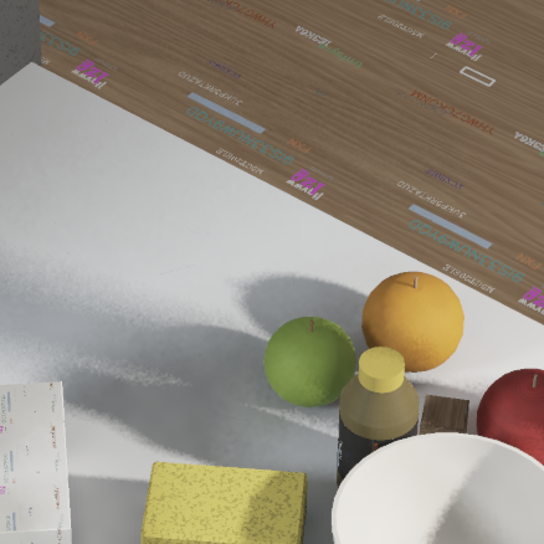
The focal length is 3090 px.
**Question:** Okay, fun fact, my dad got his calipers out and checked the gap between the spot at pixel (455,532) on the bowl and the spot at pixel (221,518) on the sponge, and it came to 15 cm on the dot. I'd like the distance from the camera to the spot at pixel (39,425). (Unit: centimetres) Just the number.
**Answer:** 193

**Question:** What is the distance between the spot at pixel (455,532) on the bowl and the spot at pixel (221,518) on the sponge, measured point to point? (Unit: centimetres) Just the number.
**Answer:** 15

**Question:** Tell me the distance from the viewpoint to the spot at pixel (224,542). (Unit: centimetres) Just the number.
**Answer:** 191

